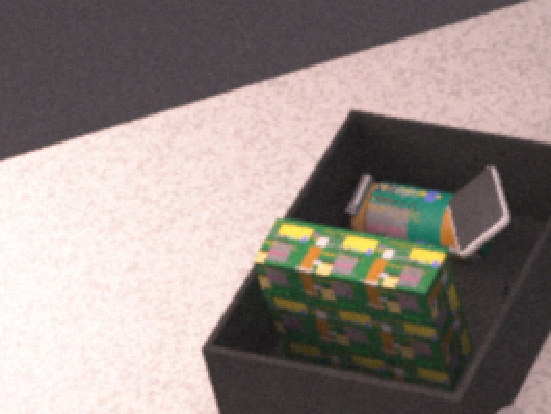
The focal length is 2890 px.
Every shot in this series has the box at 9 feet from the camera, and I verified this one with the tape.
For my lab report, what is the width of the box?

0.7 feet

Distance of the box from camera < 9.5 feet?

Yes

